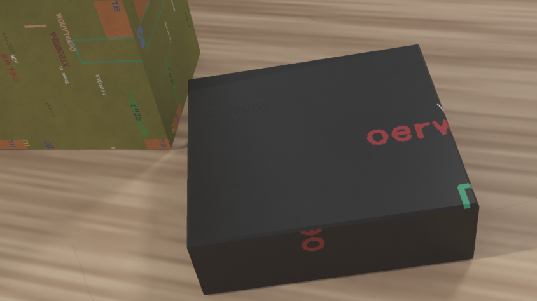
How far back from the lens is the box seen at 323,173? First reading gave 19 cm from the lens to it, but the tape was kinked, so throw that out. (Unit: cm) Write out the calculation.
Real size ≈ 8.0 cm
Opposite edges: (187, 186), (457, 149)
Size in pixels = √((457 − 187)² + (186 − 149)²) = 273 px
Focal length ≈ 710 px
Distance = focal length × real size ÷ size in pixels = 710 × 8.0 ÷ 273 = 20.8 cm
